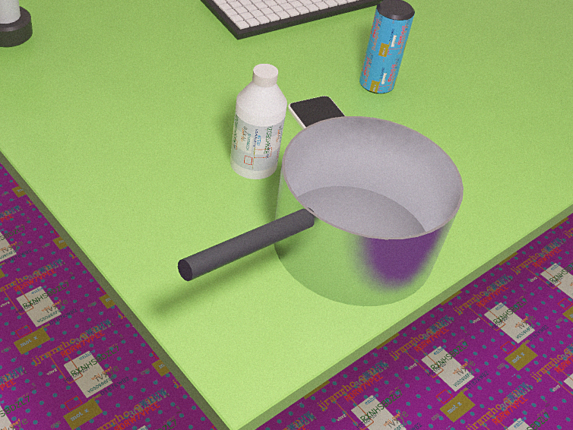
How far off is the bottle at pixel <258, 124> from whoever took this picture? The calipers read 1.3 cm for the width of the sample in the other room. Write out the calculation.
Physical span ≈ 6.1 cm
Opposite edges: (234, 118), (283, 124)
Span in the image = √((283 - 234)² + (124 - 118)²) = 49 px
Focal length ≈ 790 px
Distance from the camera = focal length · physical span / span in the image = 790 · 6.1 / 49 = 98.3 cm
